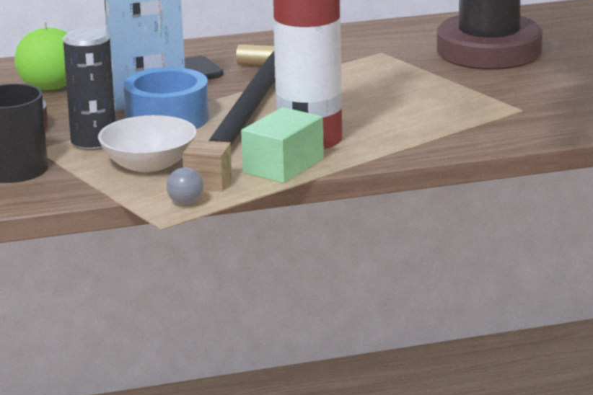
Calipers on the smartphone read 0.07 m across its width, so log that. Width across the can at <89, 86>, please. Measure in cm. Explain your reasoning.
Depth ≈ 194.0 cm
Edges: (66, 90), (113, 87)
Size in the image = sqrt((113 - 66)^2 + (90 - 87)^2) = 47 px
Focal length ≈ 1700 px
Real size = depth * size in the image / focal length = 194.0 * 47 / 1700 = 5.4 cm
